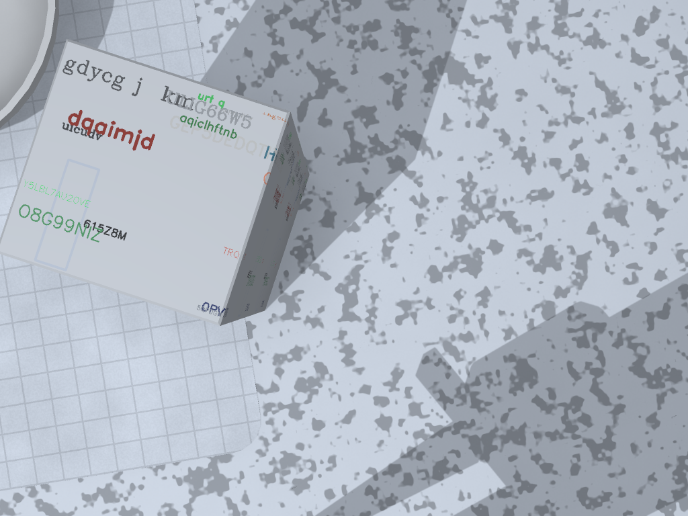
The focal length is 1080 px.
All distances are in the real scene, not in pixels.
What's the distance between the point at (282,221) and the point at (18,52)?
162 mm.

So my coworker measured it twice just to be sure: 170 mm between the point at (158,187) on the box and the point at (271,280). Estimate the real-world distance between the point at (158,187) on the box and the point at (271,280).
170 mm.

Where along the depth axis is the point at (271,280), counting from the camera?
489 mm.

